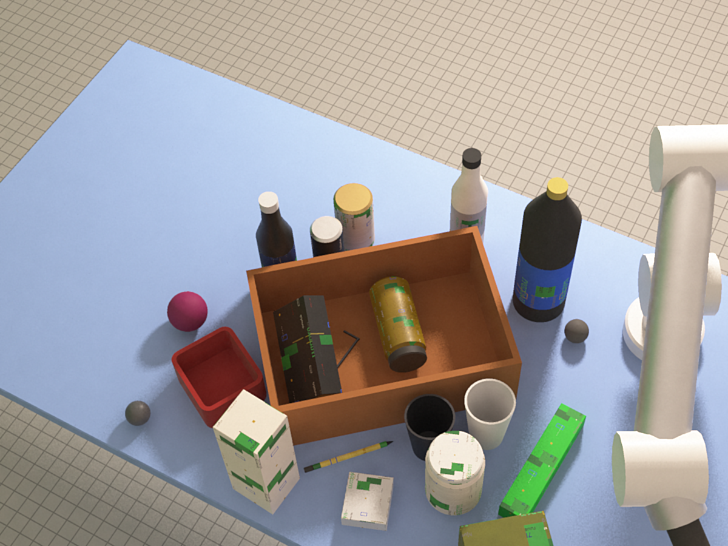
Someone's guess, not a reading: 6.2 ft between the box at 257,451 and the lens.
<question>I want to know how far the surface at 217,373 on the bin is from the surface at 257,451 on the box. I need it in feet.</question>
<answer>1.1</answer>
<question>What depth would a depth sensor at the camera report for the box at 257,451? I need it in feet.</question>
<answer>5.1</answer>
